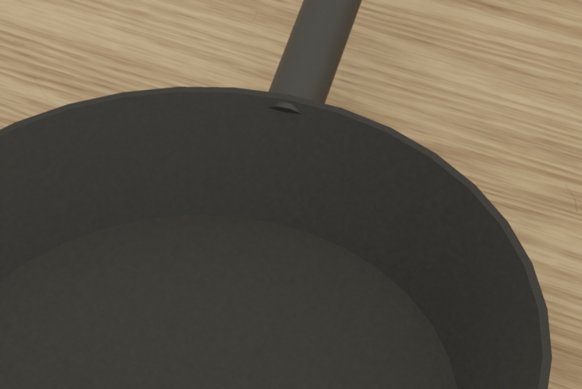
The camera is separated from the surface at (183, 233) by 66.4 cm.
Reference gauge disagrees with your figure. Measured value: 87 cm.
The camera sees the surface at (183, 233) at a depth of 87 cm.
